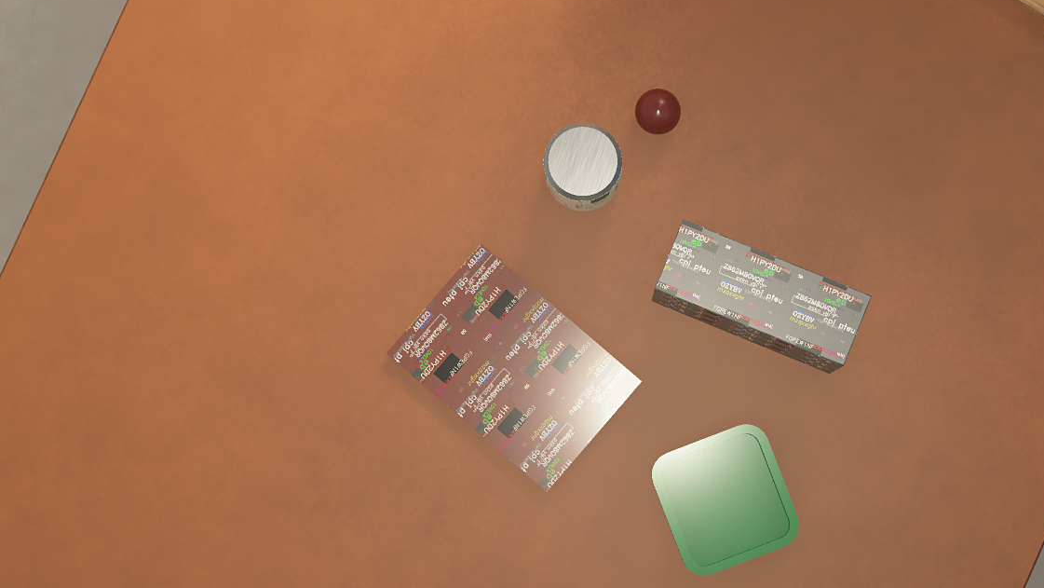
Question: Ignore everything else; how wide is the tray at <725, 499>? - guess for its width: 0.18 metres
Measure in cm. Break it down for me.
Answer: Depth ≈ 329.5 cm
Edges: (667, 522), (782, 477)
Apparent size = √((782 − 667)² + (522 − 477)²) = 123 px
Focal length ≈ 3850 px
True size = depth × apparent size / focal length = 329.5 × 123 / 3850 = 10.5 cm
